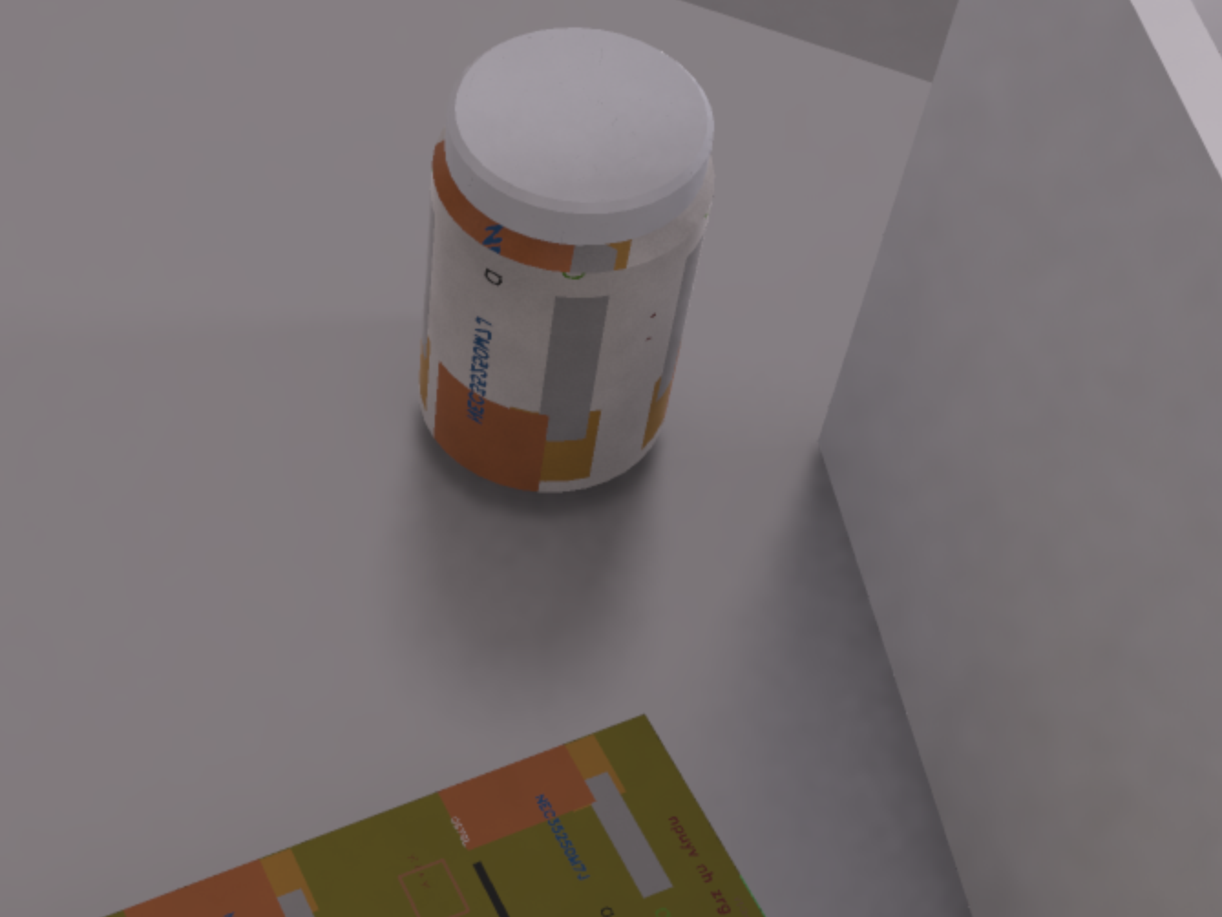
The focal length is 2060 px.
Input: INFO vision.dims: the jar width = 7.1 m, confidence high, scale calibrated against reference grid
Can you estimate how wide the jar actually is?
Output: That 7.1 m doesn't fit this picture. I'd estimate 7.1 centimetres.
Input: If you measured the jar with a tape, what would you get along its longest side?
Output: Roughly 13 centimetres at its longest.
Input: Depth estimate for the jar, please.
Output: It's roughly 52.5 centimetres from the lens.
